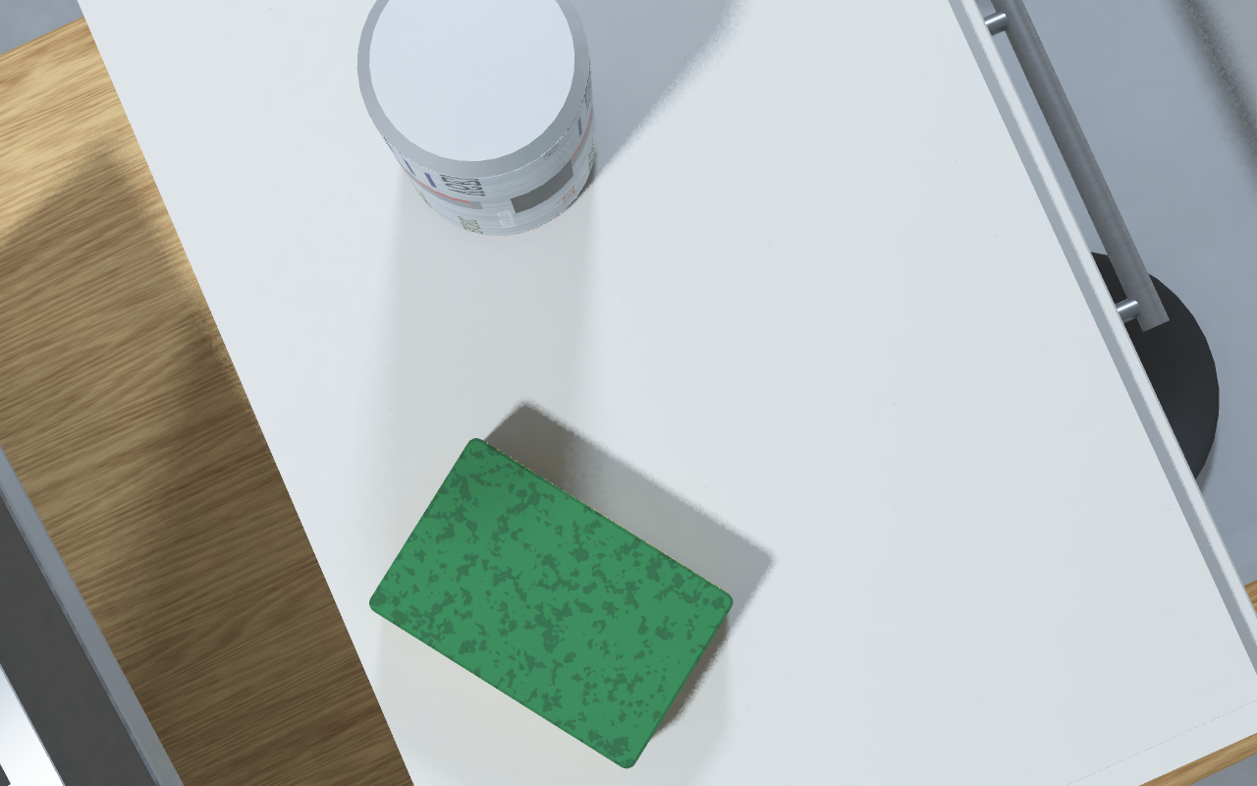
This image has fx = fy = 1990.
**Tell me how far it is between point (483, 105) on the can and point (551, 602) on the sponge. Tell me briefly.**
Roughly 0.167 meters.

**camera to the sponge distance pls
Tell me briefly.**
Roughly 0.637 meters from the viewpoint.

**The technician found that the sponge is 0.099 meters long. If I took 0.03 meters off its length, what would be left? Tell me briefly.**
That comes to 0.069 meters.

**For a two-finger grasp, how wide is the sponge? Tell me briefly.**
0.065 meters

